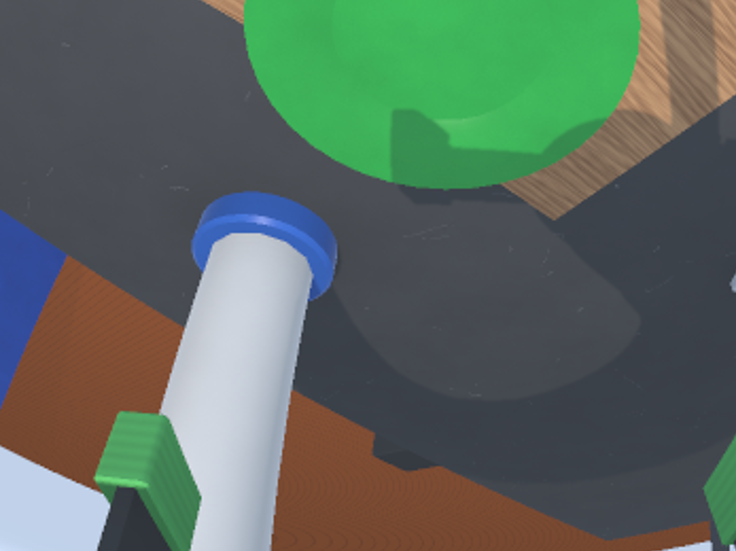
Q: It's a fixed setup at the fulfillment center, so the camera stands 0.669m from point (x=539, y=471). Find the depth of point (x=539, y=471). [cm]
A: 66.9
